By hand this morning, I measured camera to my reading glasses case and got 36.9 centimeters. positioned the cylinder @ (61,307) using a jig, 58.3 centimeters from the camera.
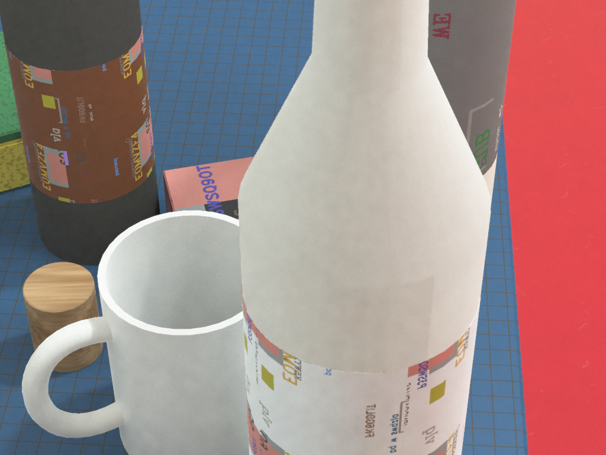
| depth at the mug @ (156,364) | 51.6 centimeters |
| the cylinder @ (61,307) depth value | 58.3 centimeters |
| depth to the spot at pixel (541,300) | 188 centimeters |
